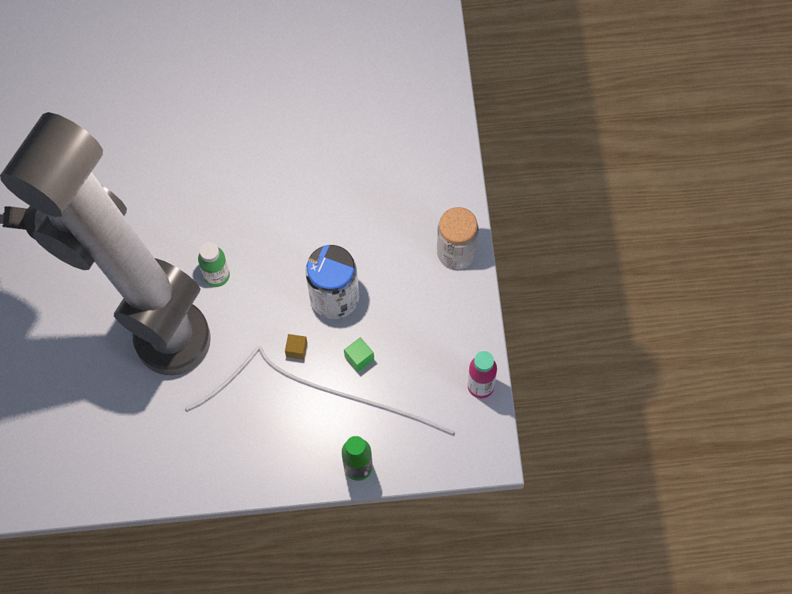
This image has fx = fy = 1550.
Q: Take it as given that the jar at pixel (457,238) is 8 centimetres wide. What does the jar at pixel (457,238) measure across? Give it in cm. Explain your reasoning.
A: True size = 8.0 cm (given)
So the width is 8.0 cm.
